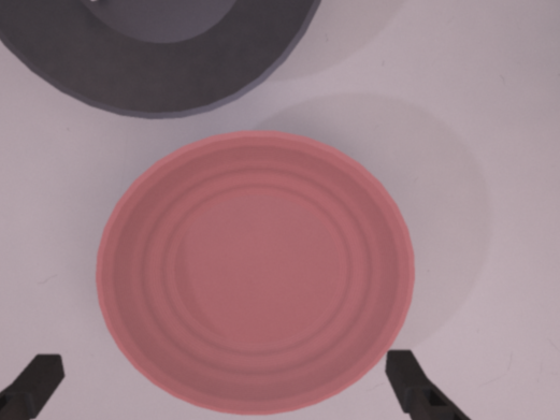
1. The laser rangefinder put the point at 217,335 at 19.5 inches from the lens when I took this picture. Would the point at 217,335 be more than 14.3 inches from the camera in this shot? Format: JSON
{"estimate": true}
